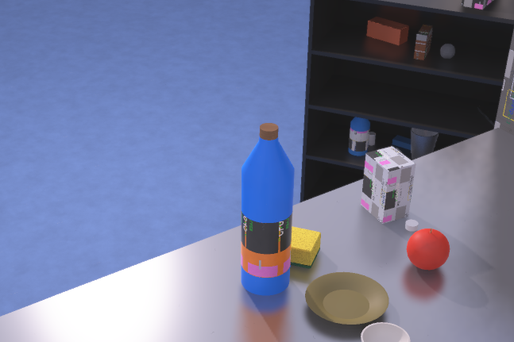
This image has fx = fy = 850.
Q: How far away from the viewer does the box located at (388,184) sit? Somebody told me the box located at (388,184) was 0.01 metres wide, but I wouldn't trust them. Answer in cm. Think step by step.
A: Physical span ≈ 10.0 cm
Edge pixels: (363, 182), (412, 187)
Span in pixels = √((412 - 363)² + (187 - 182)²) = 49 px
Depth = focal length × physical span / span in pixels = 850 × 10.0 / 49 = 173.5 cm
